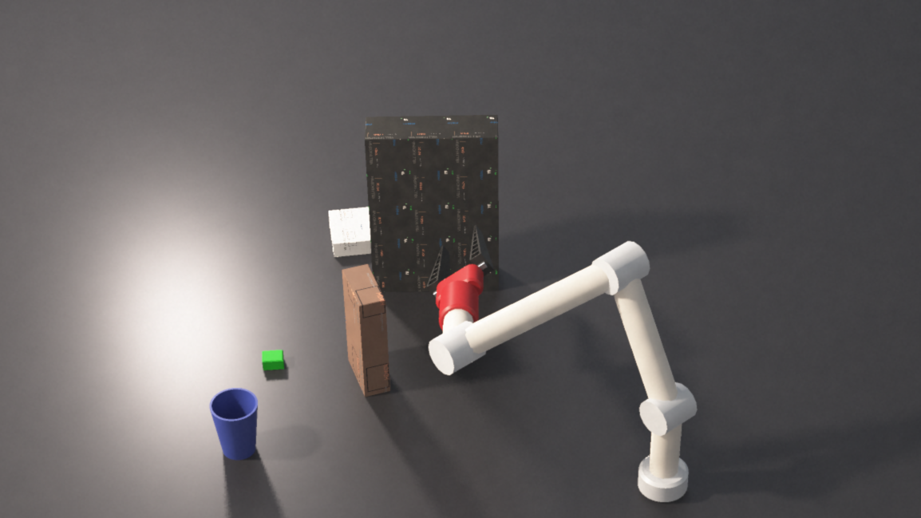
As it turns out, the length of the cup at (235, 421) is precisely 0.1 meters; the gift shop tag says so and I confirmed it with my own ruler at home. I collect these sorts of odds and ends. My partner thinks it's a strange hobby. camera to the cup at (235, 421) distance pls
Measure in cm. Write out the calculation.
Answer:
Physical size = 10.0 cm (from the question)
Opposite edges: (233, 388), (233, 459)
Size in pixels = 459 − 388 = 71 px
Focal length ≈ 1930 px
Depth = focal length × physical size ÷ size in pixels = 1930 × 10.0 ÷ 71 = 271.8 cm
